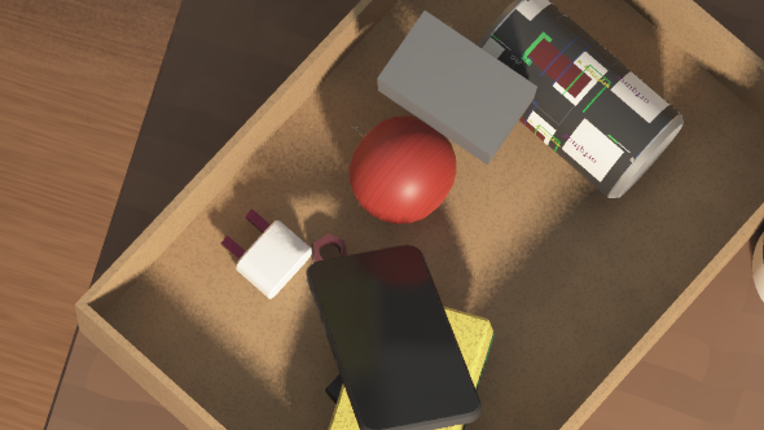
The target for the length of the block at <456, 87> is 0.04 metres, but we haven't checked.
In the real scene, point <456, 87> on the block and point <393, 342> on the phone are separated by 0.15 metres, point to point.
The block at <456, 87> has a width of 0.05 metres.
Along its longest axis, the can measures 0.12 metres.
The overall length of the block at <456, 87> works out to 0.08 metres.
